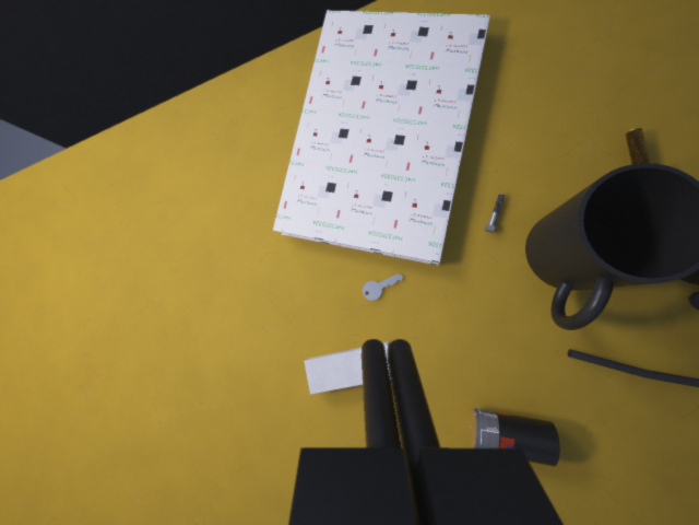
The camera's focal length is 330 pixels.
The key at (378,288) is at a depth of 32.5 cm.
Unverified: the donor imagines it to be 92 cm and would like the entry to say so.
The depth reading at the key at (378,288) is 32.5 cm.
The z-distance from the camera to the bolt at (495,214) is 30.7 cm.
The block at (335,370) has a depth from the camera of 30.8 cm.
